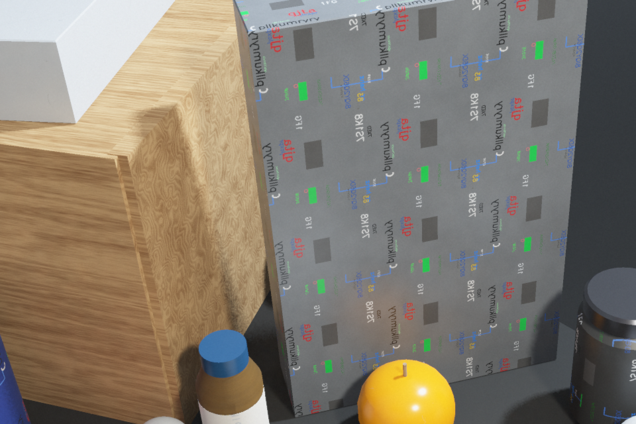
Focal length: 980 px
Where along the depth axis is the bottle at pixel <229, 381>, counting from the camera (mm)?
607 mm.

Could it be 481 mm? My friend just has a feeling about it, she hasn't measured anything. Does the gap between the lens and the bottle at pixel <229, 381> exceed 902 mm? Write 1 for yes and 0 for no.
0

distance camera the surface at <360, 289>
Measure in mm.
635 mm.

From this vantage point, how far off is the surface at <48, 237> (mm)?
612 mm.

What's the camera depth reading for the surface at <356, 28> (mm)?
533 mm.

